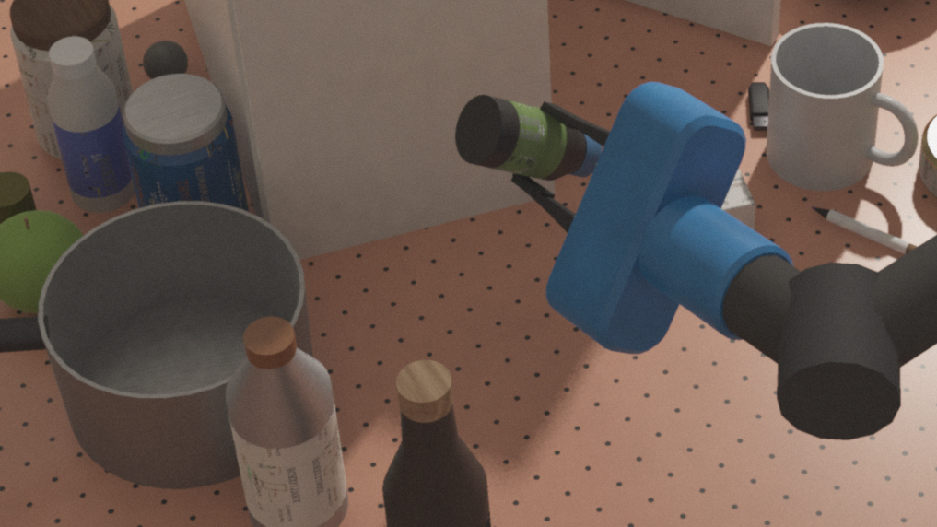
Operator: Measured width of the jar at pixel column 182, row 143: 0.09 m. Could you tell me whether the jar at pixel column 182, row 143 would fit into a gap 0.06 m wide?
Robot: No.
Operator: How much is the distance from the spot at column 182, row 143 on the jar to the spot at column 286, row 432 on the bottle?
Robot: Roughly 0.32 m.
